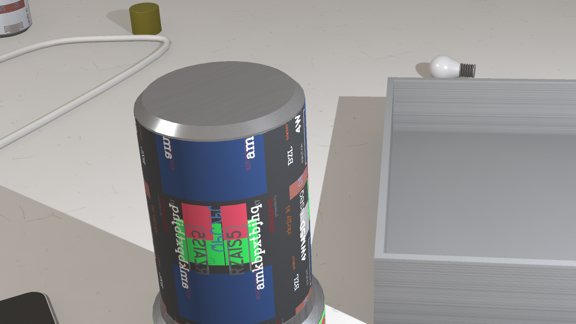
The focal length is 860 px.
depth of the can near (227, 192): 35.4 cm
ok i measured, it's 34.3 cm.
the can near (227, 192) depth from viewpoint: 34.3 cm
